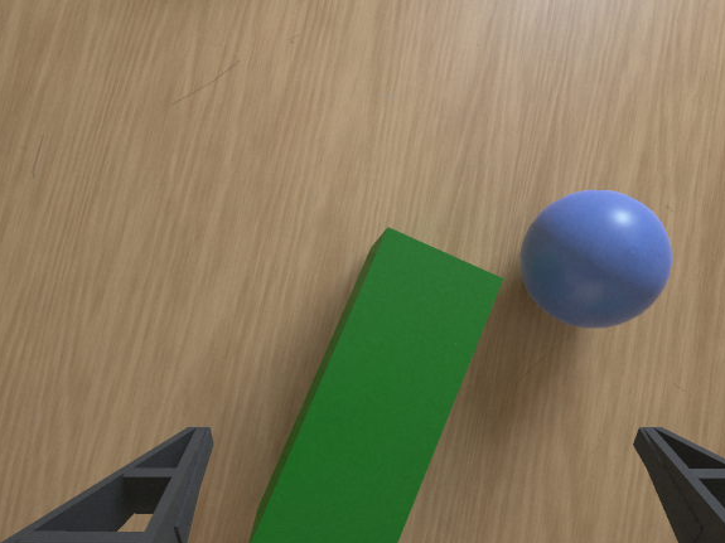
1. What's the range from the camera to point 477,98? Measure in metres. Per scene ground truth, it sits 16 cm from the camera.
Using the given value, 0.16 m.
